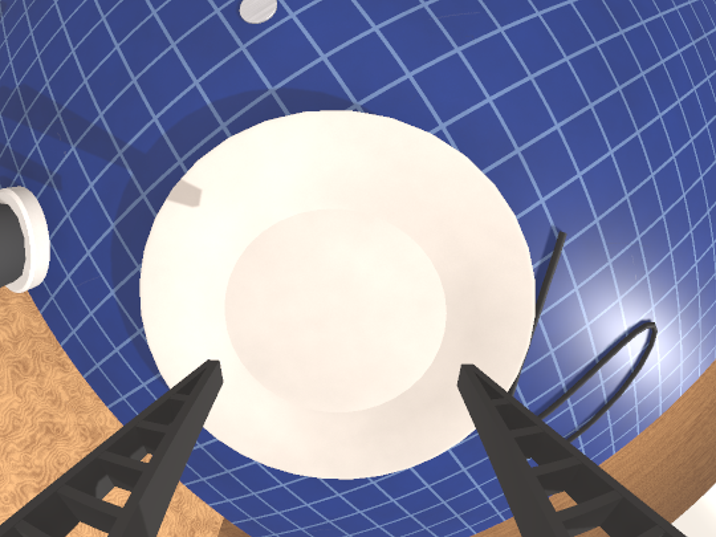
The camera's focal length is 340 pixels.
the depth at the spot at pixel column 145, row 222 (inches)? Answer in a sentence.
I'd estimate 7.6 inches.
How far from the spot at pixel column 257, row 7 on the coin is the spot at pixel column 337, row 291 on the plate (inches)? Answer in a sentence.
They're about 7.2 inches apart.
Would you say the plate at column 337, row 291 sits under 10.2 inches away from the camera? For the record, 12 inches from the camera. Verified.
No.
